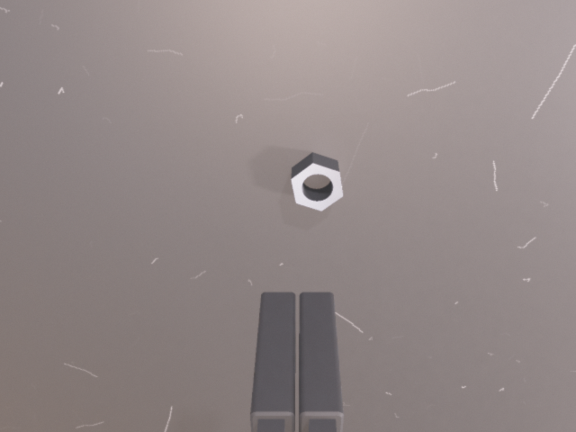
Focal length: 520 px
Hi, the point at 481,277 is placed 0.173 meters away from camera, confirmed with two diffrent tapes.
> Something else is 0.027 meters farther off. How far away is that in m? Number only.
0.2
